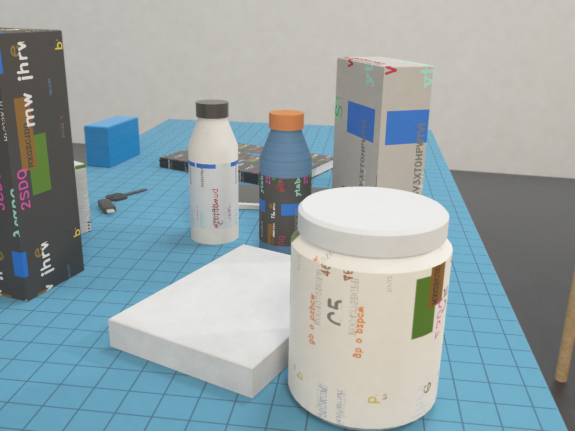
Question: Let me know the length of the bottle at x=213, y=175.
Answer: The overall length of the bottle at x=213, y=175 works out to 0.135 metres.

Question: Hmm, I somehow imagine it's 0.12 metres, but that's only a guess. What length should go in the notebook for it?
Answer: Along its longest axis, the bottle at x=213, y=175 measures 0.135 metres.

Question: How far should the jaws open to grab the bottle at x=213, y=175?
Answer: For the bottle at x=213, y=175, the width is 0.045 metres.

